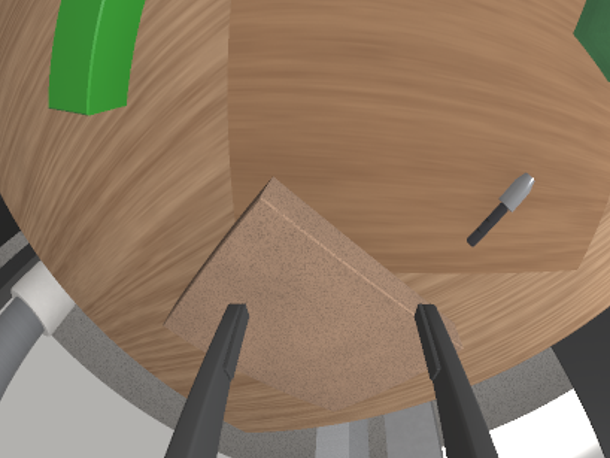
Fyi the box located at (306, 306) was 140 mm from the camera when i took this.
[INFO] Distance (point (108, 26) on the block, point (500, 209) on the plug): 214 mm.
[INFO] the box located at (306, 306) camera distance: 140 mm.
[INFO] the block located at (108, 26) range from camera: 81 mm.
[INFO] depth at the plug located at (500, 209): 120 mm.
